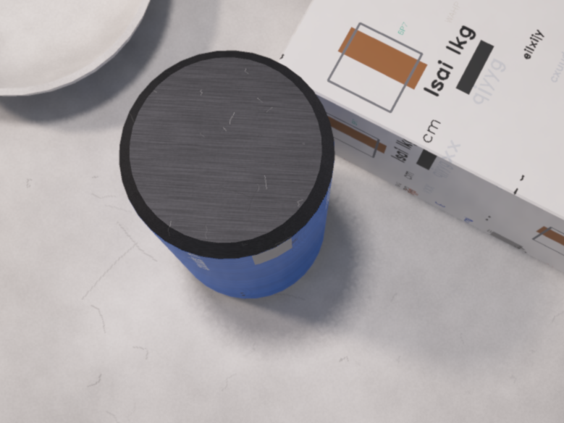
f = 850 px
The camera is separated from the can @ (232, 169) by 10 inches.
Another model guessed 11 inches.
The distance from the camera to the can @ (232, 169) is 10 inches.
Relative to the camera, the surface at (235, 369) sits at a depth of 14 inches.
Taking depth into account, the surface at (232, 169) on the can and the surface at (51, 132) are 6 inches apart.
